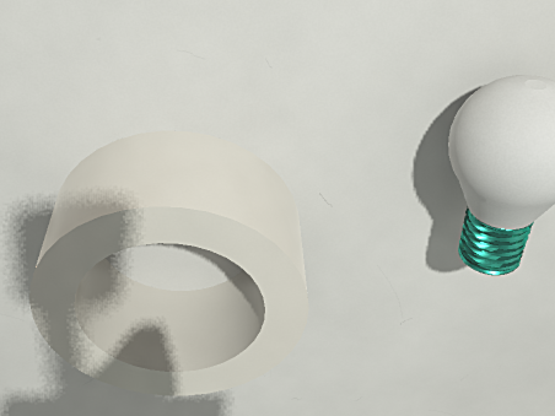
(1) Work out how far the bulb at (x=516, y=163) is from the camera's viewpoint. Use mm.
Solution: 242
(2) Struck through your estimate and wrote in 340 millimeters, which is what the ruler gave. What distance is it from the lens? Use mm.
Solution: 340
